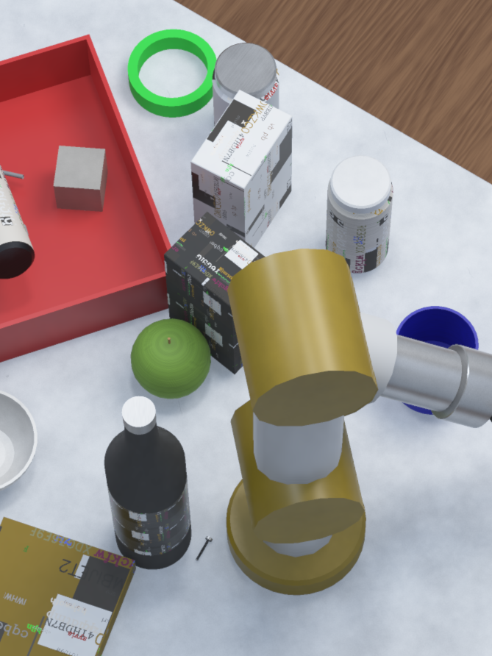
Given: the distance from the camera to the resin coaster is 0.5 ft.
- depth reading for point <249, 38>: 12 ft.
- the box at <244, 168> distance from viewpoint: 8.3 ft.
